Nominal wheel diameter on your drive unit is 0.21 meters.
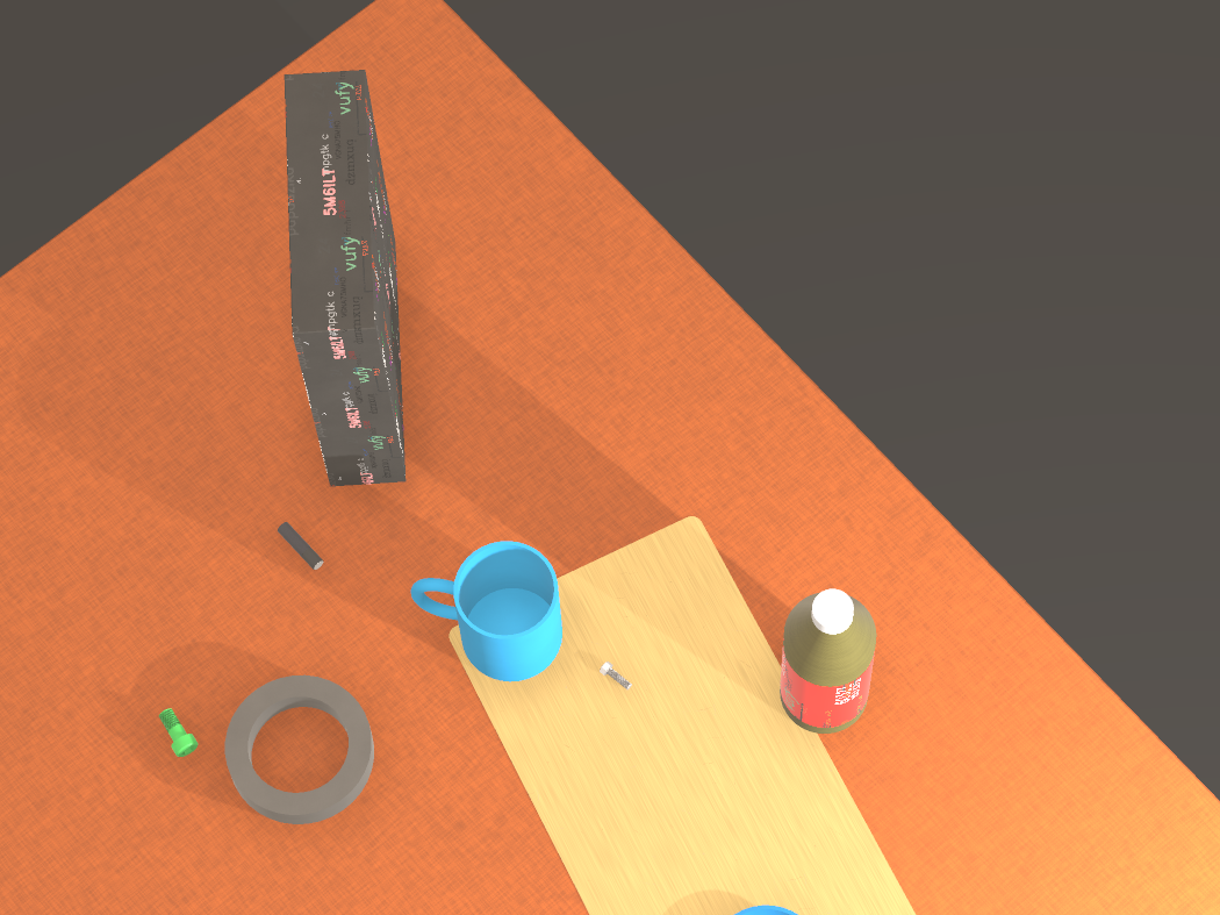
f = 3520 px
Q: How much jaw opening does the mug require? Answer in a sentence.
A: The mug measures 0.1 meters across.
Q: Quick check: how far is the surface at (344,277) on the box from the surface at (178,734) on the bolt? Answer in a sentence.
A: As the crow flies, the surface at (344,277) on the box to the surface at (178,734) on the bolt is 0.4 meters.
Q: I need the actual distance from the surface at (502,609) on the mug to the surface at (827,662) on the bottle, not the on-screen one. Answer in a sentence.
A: Measured point to point, the surface at (502,609) on the mug and the surface at (827,662) on the bottle are 0.3 meters apart.
